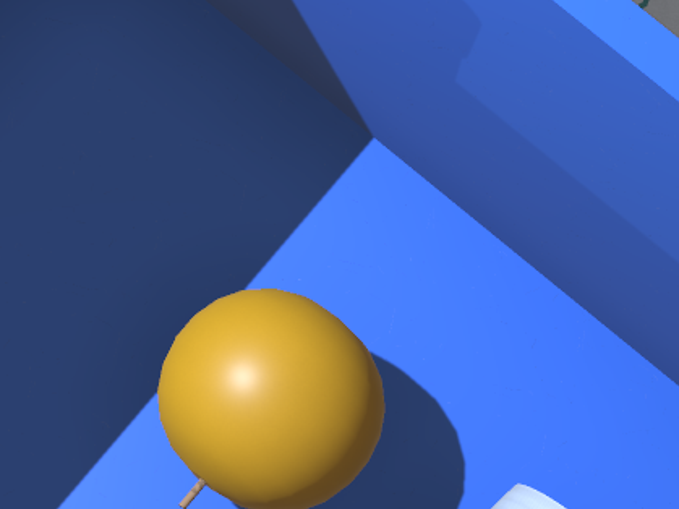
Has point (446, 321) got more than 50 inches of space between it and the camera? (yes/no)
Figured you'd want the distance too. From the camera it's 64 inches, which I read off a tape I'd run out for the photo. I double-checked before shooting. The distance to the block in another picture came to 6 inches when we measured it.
Yes.
